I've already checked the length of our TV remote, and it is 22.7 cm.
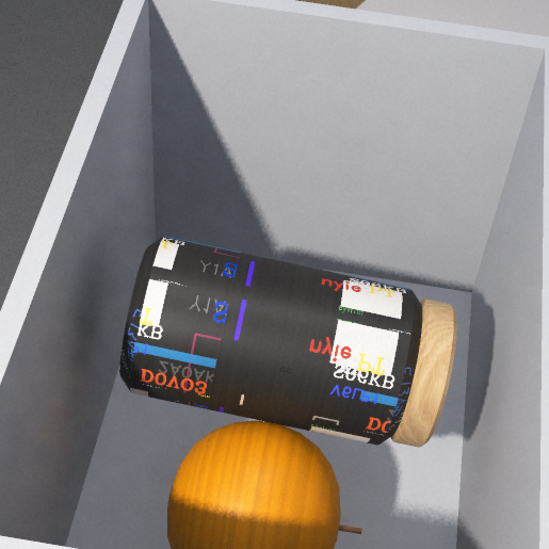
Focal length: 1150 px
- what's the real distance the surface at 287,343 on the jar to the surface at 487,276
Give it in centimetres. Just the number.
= 16.3
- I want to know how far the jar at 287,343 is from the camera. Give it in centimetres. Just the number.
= 46.6
